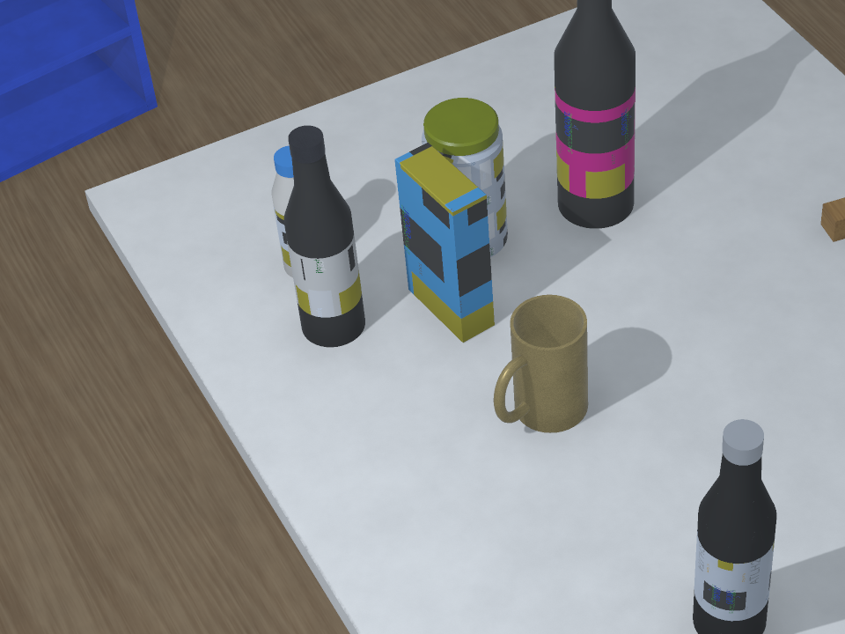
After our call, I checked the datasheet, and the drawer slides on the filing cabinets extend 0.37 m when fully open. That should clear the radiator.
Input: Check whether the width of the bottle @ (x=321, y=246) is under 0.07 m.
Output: Yes
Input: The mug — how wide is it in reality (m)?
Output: 0.07 m
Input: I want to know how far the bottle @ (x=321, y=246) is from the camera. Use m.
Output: 1.71 m
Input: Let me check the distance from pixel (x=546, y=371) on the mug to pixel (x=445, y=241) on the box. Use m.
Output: 0.16 m
